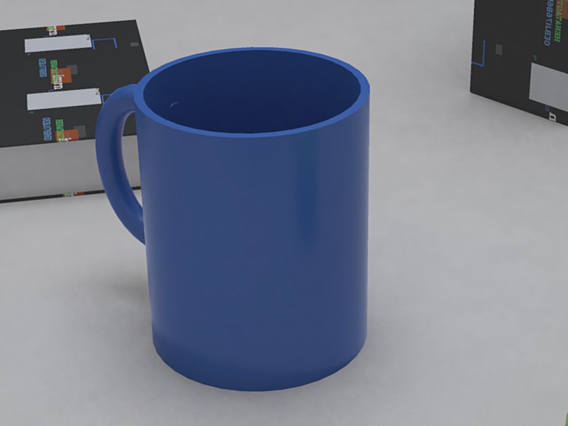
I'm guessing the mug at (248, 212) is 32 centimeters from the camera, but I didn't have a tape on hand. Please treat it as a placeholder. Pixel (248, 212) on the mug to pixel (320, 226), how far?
2.5 centimeters
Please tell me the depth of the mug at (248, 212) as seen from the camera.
41.3 centimeters
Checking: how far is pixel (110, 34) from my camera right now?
67.6 centimeters
